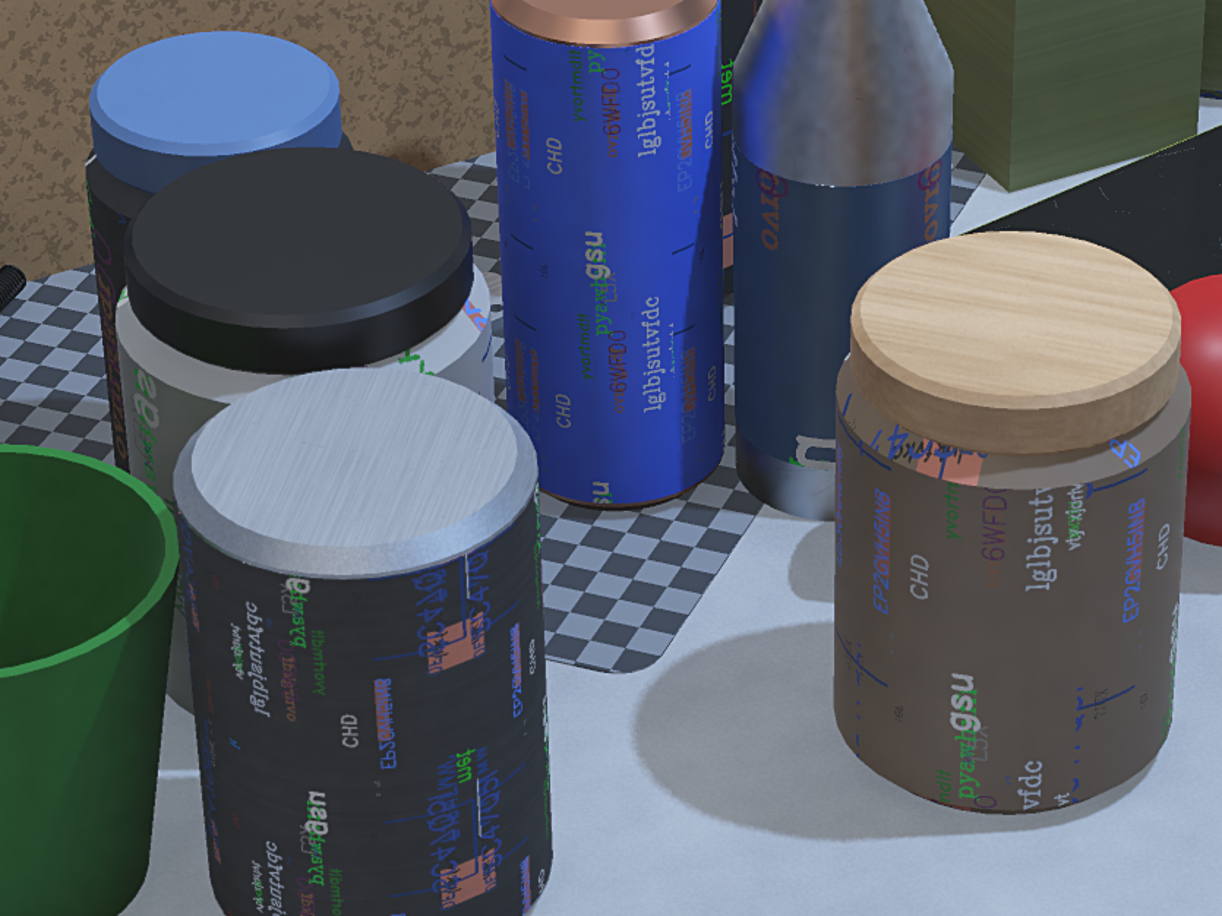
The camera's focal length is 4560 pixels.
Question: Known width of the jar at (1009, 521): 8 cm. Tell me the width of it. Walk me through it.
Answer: Actual size ≈ 8.0 cm (your figure)
Answer: 8.0 cm
